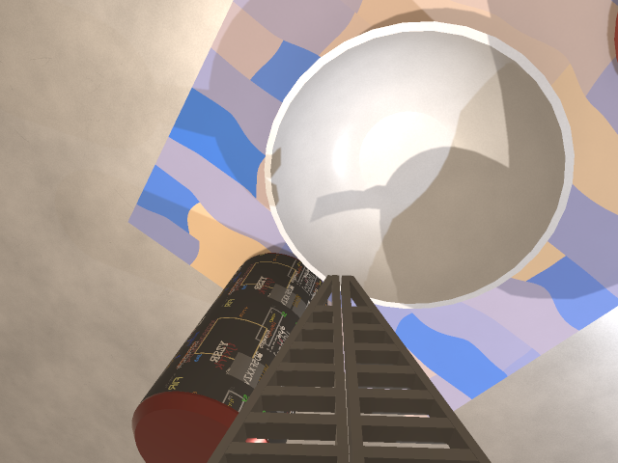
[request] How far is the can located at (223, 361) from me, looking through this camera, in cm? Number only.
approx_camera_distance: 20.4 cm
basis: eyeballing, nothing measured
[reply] 17
